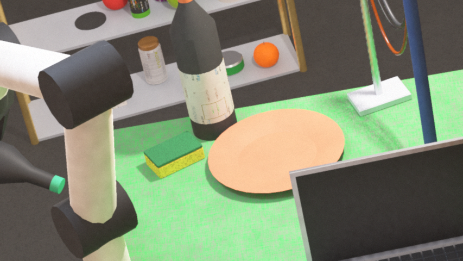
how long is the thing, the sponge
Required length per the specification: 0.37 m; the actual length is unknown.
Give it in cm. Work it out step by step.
Depth ≈ 323.2 cm
Edges: (149, 166), (199, 142)
Span in pixels = √((199 - 149)² + (166 - 142)²) = 55 px
Focal length ≈ 1720 px
Real span = depth · span in pixels / focal length = 323.2 · 55 / 1720 = 10.3 cm
